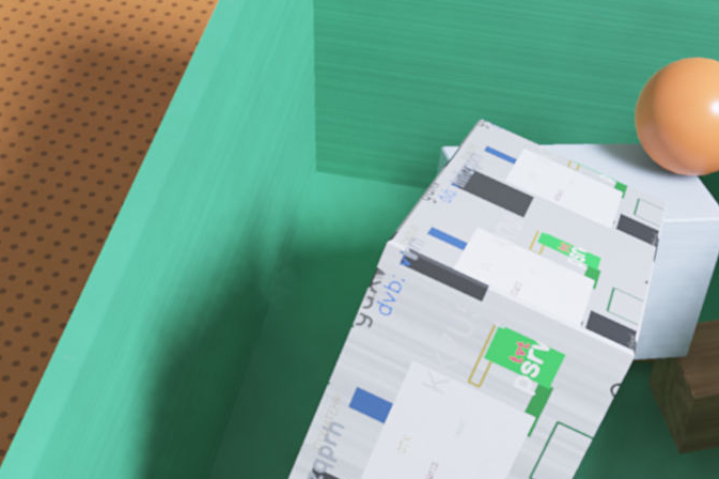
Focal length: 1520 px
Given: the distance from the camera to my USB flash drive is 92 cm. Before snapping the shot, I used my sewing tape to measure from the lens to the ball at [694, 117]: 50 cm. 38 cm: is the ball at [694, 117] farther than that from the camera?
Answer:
yes
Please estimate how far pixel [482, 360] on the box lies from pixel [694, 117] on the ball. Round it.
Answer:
18 cm
